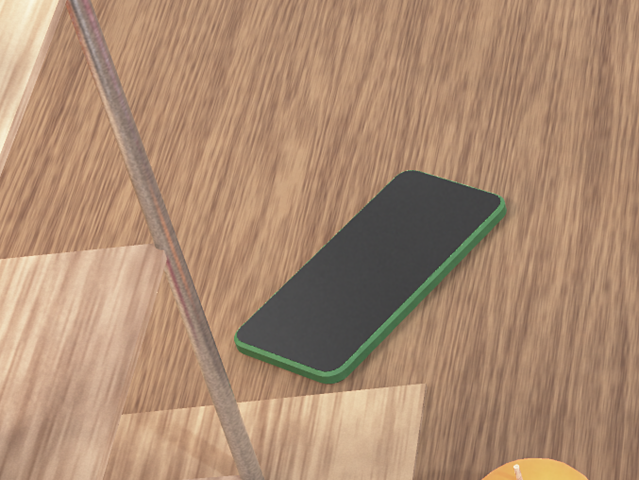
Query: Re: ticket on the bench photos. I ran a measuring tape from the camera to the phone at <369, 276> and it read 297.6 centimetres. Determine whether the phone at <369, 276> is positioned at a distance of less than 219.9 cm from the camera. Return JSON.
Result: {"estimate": false}
